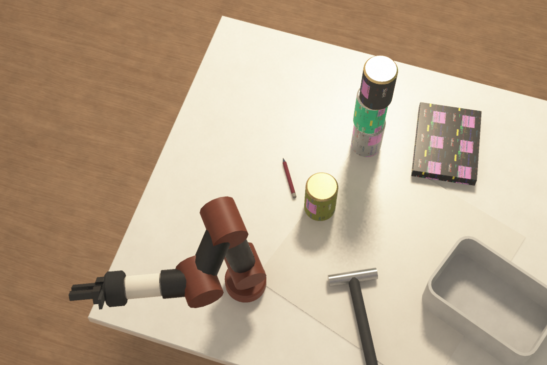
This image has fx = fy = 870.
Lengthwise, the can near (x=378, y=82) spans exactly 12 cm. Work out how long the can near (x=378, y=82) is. 12 cm.
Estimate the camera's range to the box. 204 cm.
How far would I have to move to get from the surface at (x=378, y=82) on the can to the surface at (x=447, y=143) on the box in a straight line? 35 cm.
